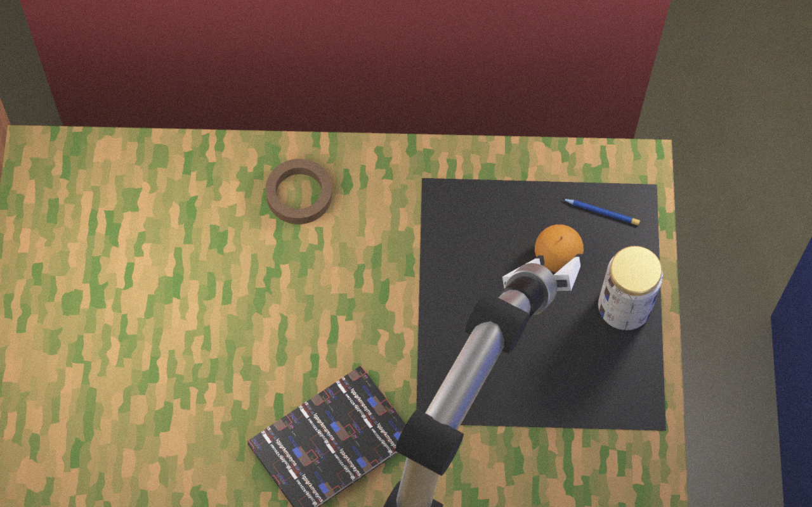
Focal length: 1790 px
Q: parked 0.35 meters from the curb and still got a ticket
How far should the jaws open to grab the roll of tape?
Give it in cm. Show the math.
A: Depth ≈ 293.0 cm
Edge pixels: (266, 191), (332, 191)
Span in the image = 332 - 266 = 66 px
Real span = depth · span in the image / focal length = 293.0 · 66 / 1790 = 10.8 cm
